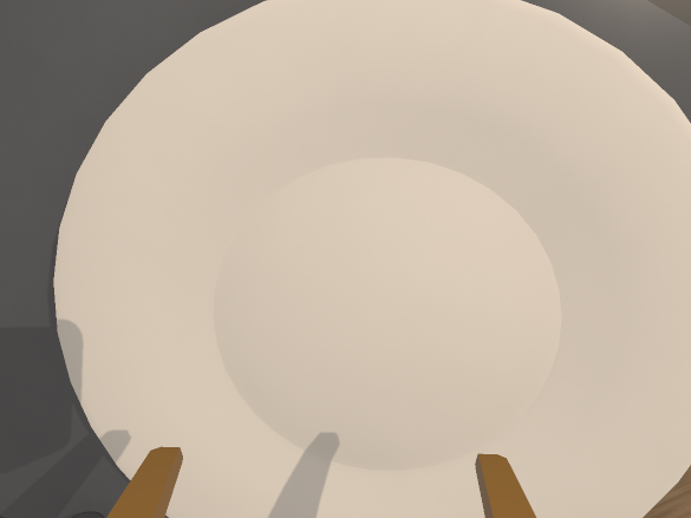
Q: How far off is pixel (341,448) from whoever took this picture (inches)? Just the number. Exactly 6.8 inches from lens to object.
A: 6.8
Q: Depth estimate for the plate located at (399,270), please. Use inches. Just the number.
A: 5.8
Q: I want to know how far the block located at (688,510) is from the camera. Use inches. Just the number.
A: 6
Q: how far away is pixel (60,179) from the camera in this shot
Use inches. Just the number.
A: 6
